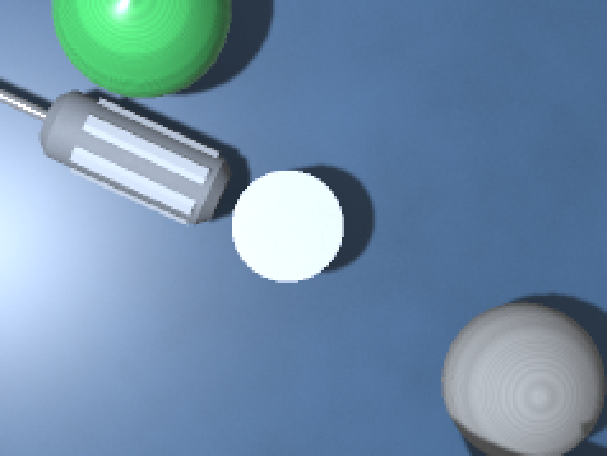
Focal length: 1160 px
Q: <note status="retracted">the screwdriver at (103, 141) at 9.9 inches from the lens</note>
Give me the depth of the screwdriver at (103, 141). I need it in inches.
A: Around 11.2 inches.
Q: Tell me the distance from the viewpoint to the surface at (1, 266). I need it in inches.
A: Around 11.9 inches.
